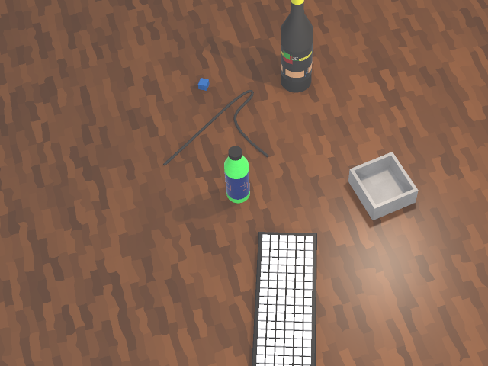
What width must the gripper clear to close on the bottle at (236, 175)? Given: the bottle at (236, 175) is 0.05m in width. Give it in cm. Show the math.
True size = 5.0 cm (given)
Answer: 5.0 cm
